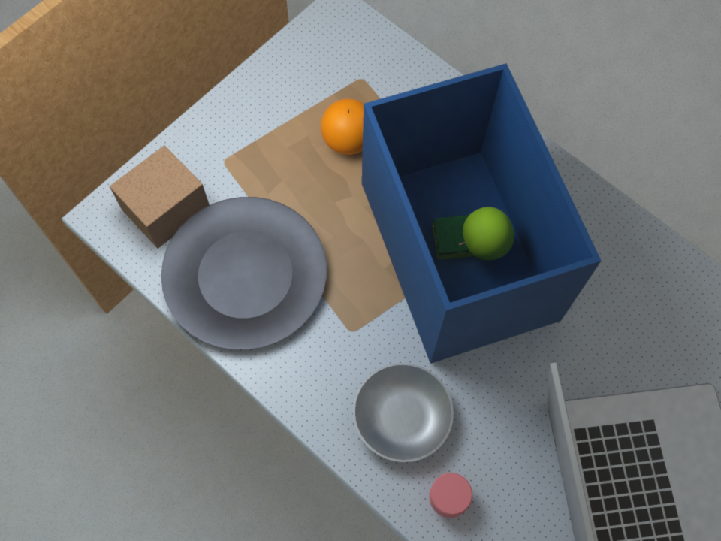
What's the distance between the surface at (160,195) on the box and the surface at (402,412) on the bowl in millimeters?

456 mm

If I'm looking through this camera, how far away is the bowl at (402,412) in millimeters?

1203 mm

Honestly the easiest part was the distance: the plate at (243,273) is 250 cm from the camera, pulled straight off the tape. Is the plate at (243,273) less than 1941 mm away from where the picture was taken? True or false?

false

